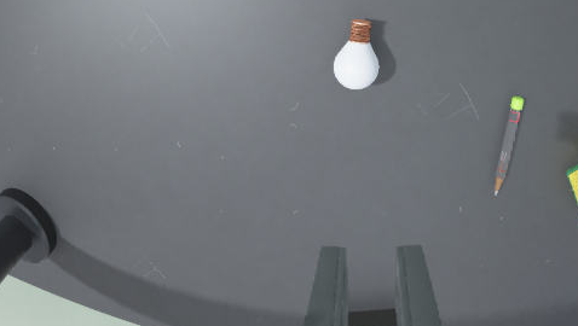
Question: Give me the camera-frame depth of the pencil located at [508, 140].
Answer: ~30.9 cm

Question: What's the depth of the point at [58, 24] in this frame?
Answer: ~33.6 cm

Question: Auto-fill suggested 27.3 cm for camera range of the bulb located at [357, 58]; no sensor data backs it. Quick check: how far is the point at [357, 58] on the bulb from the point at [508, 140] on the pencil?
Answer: ~13.5 cm

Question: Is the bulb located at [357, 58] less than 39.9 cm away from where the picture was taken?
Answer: yes

